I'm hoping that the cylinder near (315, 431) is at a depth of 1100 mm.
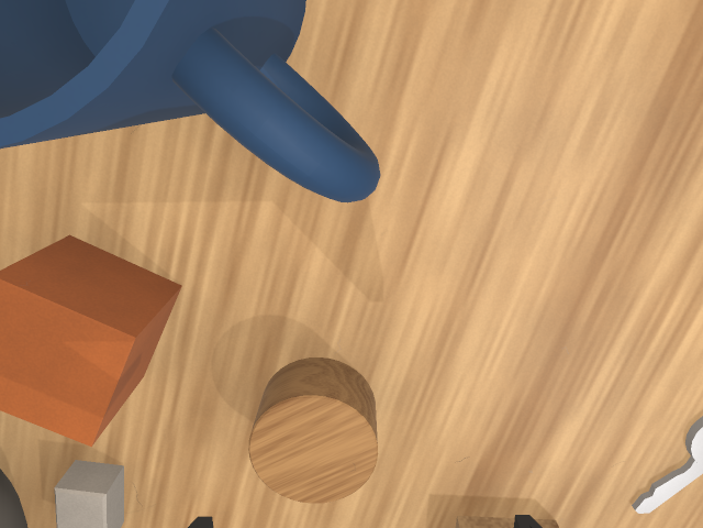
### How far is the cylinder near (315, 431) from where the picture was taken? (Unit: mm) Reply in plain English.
The cylinder near (315, 431) has a depth from the camera of 168 mm.

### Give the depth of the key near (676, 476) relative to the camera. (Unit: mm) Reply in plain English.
The distance between the lens and the key near (676, 476) is 198 mm.

